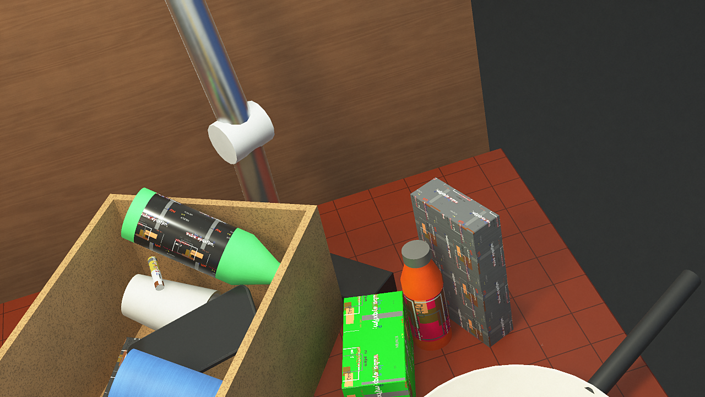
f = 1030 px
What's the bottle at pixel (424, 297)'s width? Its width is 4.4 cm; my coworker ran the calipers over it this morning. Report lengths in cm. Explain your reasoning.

Actual size ~ 4.4 cm (your figure)
Answer: 4.4 cm
